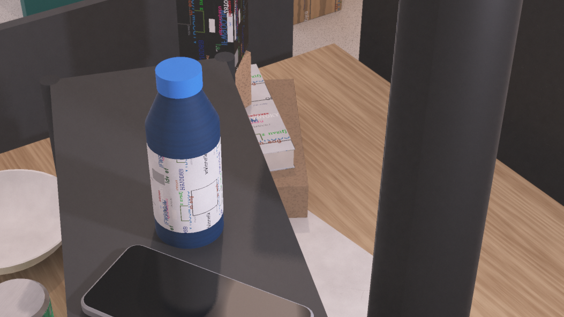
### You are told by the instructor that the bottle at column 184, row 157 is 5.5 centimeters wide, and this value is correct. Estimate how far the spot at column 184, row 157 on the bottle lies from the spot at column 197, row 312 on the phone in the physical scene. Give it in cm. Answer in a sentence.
A string stretched from the spot at column 197, row 312 on the phone to the spot at column 184, row 157 on the bottle would measure 11.4 centimeters.

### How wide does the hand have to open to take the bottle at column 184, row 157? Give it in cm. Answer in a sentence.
The width across the bottle at column 184, row 157 works out to 5.5 centimeters.

